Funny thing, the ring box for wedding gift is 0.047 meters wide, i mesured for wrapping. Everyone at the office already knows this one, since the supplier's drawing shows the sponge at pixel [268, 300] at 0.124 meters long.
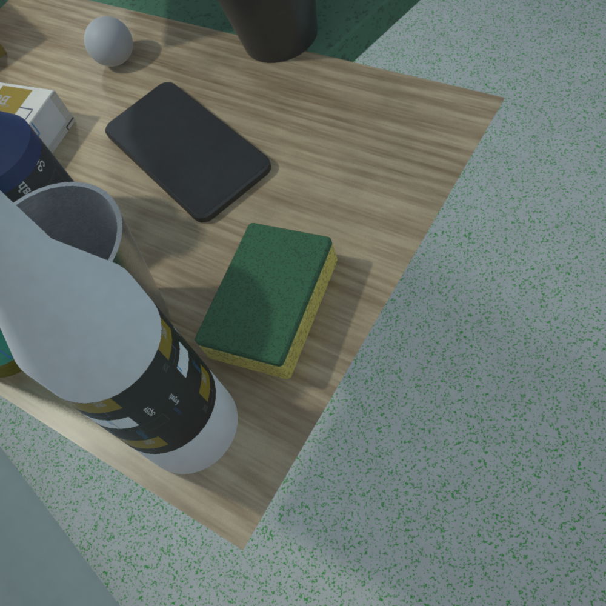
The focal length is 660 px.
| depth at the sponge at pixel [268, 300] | 0.538 meters. |
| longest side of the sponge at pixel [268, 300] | 0.124 meters. |
